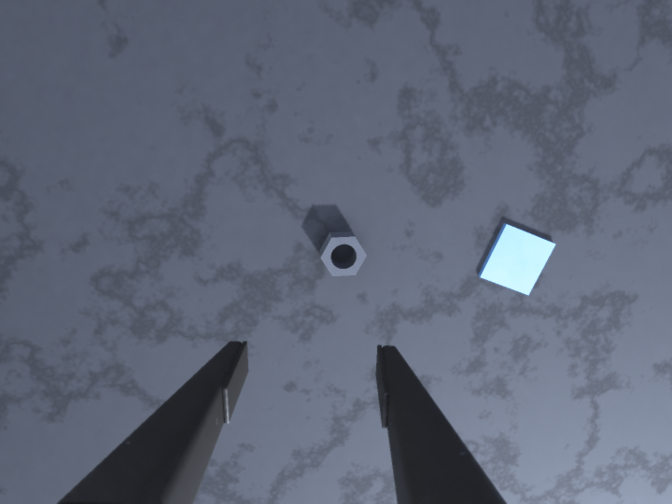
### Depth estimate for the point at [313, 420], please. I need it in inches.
15.9

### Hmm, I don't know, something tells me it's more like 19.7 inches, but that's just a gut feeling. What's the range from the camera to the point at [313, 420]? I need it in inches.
15.9

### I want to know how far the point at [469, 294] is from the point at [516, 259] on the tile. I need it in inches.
2

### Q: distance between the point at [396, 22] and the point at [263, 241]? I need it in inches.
7.5

